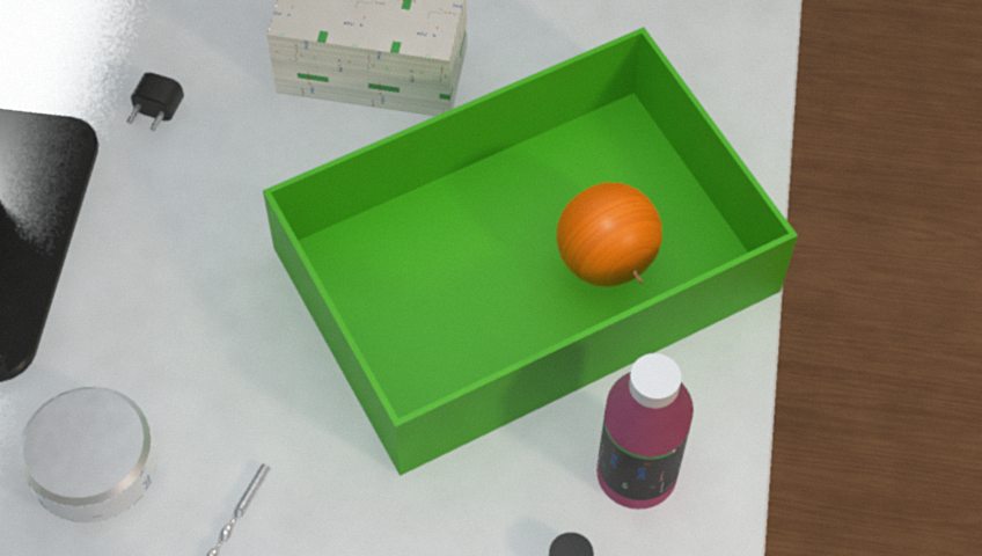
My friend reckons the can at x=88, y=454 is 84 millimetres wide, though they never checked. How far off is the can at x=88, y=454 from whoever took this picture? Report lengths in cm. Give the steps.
Actual size ≈ 8.3 cm
Edge pixels: (29, 484), (148, 424)
Size in the image = sqrt((148 - 29)^2 + (484 - 424)^2) = 133 px
Focal length ≈ 1730 px
Distance from the camera = focal length * actual size / size in the image = 1730 * 8.3 / 133 = 108.0 cm
